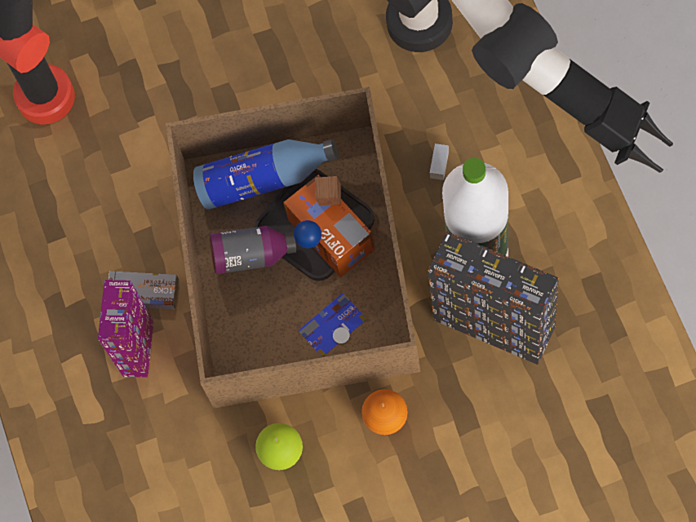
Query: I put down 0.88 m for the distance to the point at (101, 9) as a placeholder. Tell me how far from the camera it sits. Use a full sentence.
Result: Relative to the camera, the point at (101, 9) sits at a depth of 2.87 m.
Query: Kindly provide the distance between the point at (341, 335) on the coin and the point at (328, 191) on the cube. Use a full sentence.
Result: Going straight from the point at (341, 335) on the coin to the point at (328, 191) on the cube covers 0.21 m.
